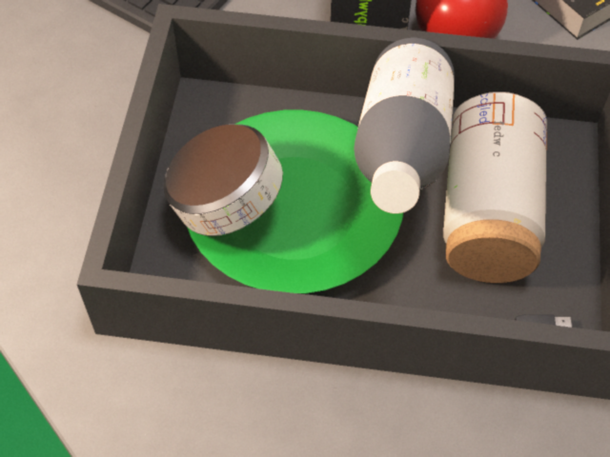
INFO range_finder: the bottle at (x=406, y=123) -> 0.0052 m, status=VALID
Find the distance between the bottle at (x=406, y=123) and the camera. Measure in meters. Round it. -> 0.0052 m can't be right. It looks like about 0.67 m.
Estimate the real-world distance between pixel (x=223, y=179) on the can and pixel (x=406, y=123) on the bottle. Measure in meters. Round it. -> Approx. 0.14 m
